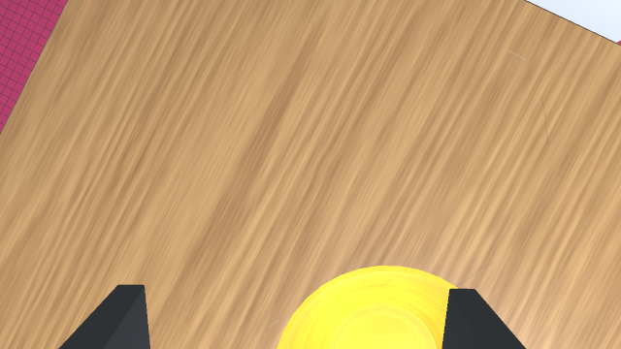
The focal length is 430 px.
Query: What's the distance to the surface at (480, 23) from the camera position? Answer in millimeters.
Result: approximately 277 mm
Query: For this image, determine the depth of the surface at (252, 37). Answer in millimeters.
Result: approximately 285 mm
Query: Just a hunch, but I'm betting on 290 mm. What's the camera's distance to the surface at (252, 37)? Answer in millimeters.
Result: approximately 285 mm
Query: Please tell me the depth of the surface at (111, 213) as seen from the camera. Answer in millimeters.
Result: approximately 287 mm
